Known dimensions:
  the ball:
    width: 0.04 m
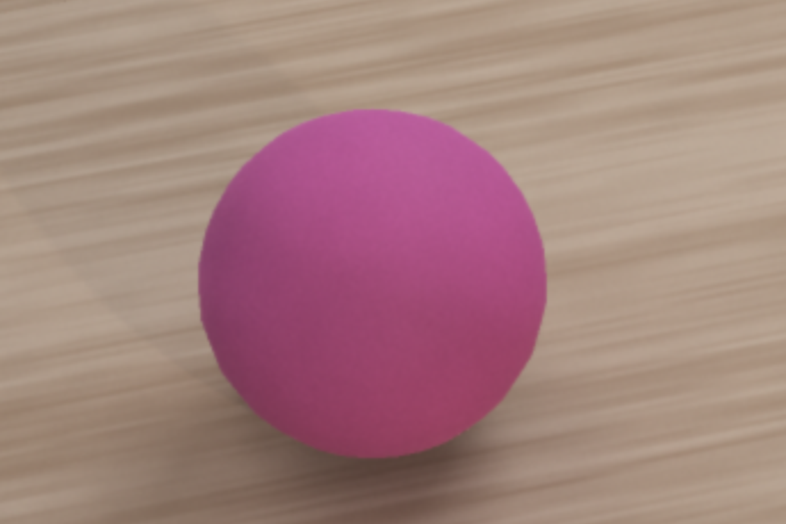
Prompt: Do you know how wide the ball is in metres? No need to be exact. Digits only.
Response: 0.04

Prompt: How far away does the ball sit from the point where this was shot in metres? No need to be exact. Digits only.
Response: 0.5

